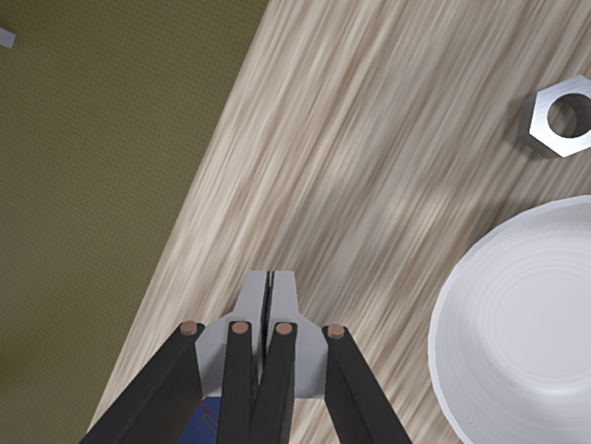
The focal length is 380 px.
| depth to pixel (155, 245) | 125 cm. |
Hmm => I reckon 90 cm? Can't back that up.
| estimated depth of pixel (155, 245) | 125 cm. |
